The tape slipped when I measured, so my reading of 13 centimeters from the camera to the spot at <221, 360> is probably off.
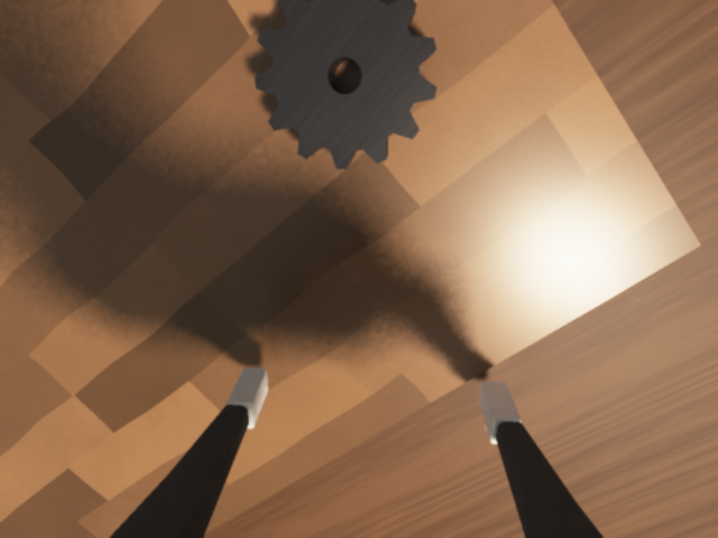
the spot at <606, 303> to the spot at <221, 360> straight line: 12.5 centimeters.
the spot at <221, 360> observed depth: 15.7 centimeters.
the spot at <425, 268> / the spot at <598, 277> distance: 5 centimeters.
